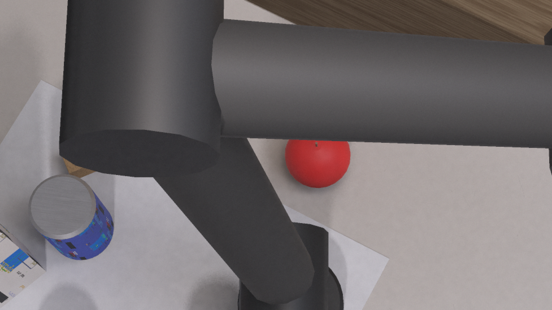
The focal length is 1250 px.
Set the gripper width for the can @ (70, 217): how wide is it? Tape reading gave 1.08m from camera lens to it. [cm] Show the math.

Distance ≈ 108.0 cm (from the question)
Endpoints: (48, 240), (95, 193)
Size in pixels = sqrt((95 - 48)^2 + (240 - 193)^2) = 66 px
Real size = distance * size in pixels / focal length = 108.0 * 66 / 1250 = 5.7 cm
